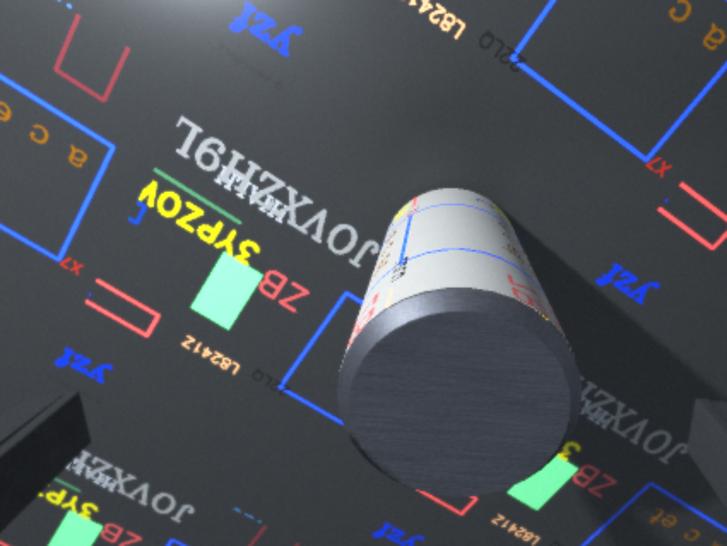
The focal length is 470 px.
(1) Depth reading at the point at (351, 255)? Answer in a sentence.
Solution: That's 246 millimetres.
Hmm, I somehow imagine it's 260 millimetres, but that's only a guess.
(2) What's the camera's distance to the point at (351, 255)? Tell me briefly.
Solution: 246 millimetres or so.
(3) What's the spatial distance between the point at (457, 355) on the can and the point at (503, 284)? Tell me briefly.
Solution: Looks like 22 millimetres.
